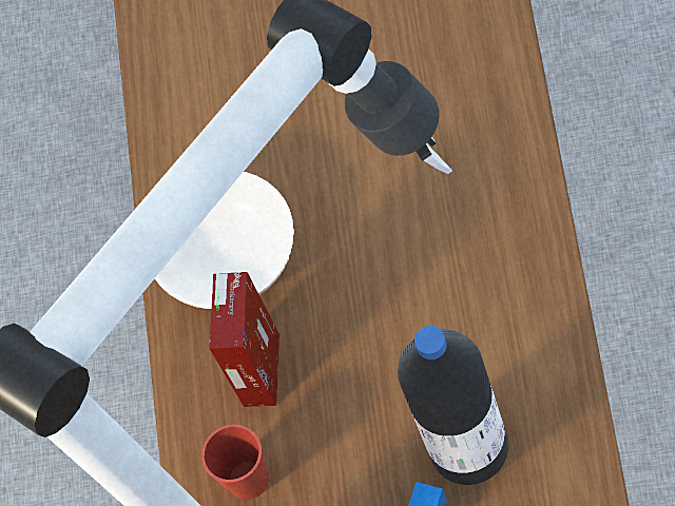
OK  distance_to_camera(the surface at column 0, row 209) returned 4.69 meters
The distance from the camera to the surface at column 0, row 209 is 4.69 meters.
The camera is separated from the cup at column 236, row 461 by 3.15 meters.
